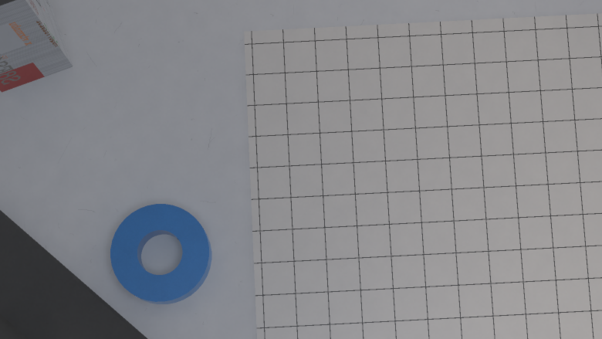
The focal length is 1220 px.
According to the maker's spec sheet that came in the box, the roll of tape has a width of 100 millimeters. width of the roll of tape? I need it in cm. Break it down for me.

Physical span = 10.0 cm (as stated)
There's nothing to calculate: the width is 10.0 cm.
